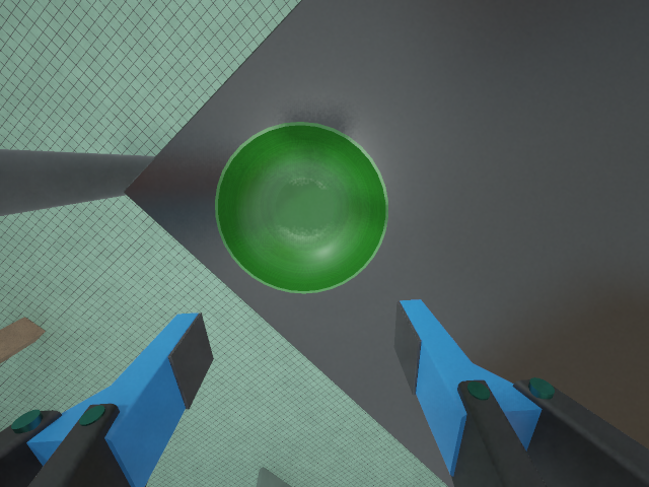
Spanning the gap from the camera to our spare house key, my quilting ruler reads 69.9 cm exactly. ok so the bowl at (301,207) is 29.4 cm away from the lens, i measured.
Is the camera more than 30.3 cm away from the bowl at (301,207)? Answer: no
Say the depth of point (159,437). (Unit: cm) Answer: 6.6 cm
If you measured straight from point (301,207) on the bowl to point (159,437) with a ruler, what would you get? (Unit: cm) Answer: 24.7 cm
